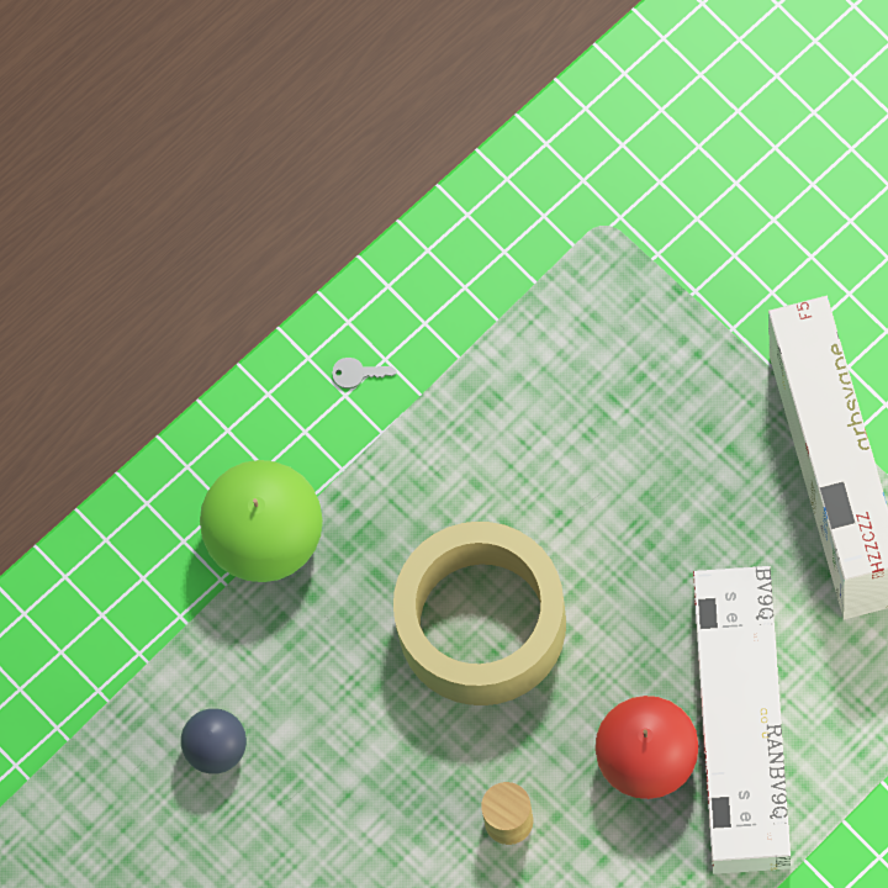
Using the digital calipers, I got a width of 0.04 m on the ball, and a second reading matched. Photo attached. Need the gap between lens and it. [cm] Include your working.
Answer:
Real size ≈ 4.0 cm, as given
Edge pixels: (190, 718), (236, 763)
Size in pixels = √((236 - 190)² + (763 - 718)²) = 64 px
Focal length ≈ 6270 px
Distance = focal length · real size / size in pixels = 6270 · 4.0 / 64 = 391.9 cm
